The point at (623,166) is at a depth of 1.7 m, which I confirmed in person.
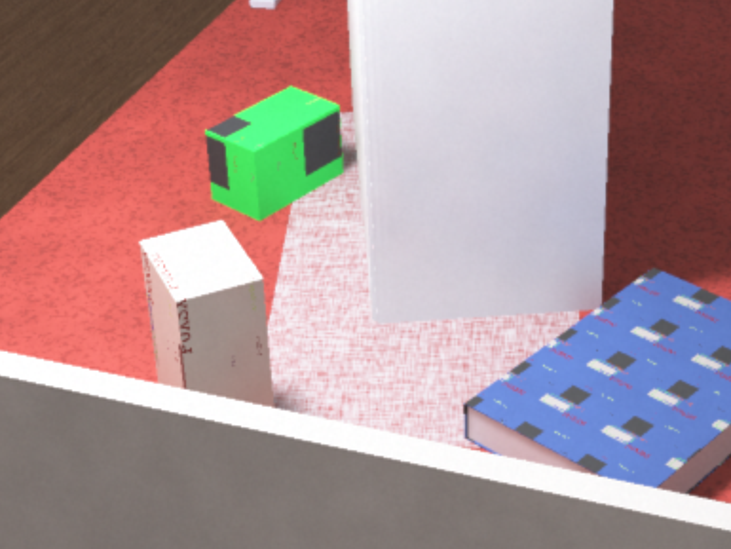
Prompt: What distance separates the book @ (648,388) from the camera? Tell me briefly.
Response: 1.34 m.

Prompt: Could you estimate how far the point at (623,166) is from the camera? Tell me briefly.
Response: 1.7 m, as you mentioned.

